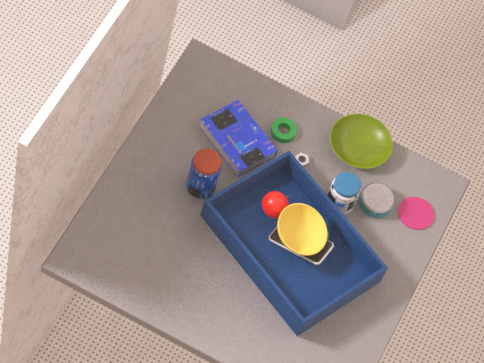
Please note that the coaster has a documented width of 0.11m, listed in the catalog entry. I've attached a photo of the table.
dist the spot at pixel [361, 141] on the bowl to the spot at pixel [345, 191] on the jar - 0.3m
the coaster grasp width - 0.11m
